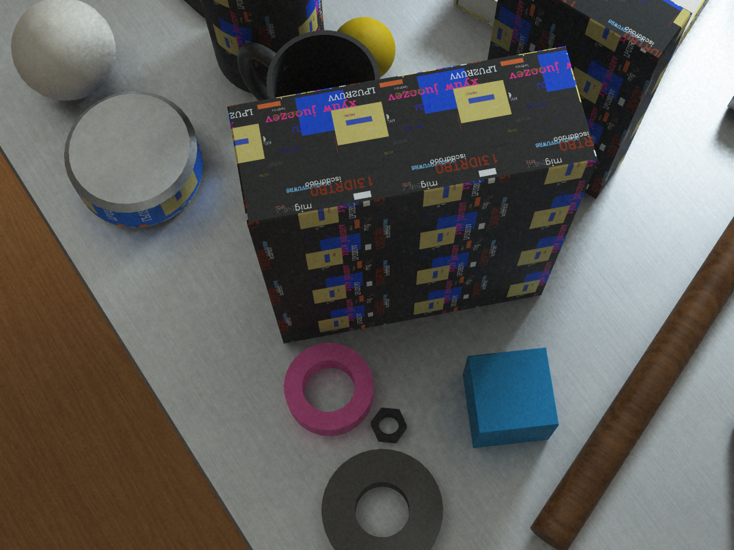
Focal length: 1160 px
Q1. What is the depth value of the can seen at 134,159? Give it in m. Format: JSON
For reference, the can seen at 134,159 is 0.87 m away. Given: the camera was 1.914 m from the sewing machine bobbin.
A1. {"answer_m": 0.87}

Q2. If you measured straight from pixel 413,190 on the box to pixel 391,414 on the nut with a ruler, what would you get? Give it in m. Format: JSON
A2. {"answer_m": 0.247}

